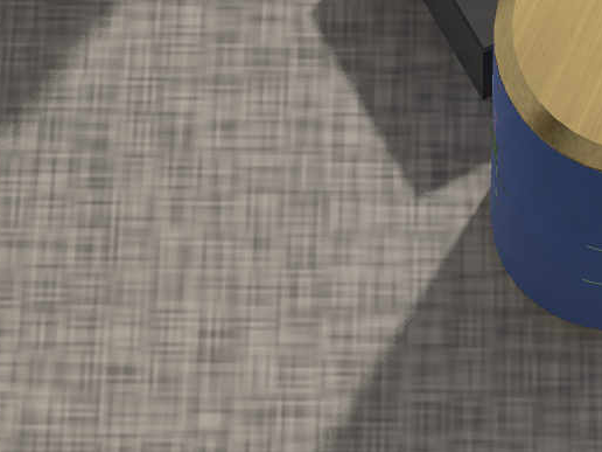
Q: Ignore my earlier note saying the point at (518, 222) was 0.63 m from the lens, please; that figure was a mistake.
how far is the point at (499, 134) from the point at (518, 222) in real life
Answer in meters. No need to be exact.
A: Somewhere around 0.04 m.
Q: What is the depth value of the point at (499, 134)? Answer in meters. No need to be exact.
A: The point at (499, 134) sits about 0.48 m away.
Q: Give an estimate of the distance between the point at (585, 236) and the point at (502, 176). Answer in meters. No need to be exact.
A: I'd say 0.03 m.
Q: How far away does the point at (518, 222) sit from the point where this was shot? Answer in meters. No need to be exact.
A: 0.51 m or so.
